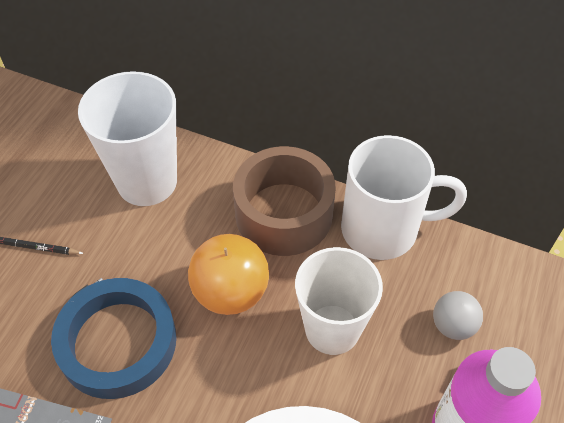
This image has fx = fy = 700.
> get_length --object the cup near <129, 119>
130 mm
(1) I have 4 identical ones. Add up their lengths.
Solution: Going by the figure you gave, it's 520 mm.
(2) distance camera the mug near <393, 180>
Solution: That's 683 mm.
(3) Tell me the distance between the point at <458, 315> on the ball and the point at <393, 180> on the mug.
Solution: Straight line: 155 mm.
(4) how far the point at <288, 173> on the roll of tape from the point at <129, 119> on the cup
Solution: 167 mm
